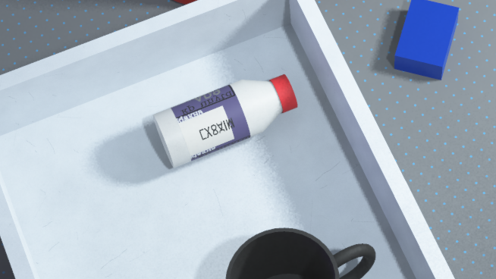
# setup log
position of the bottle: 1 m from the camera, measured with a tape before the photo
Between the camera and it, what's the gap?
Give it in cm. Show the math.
Depth = 100.0 cm (from the question)
There's nothing to calculate: the depth is 100.0 cm.
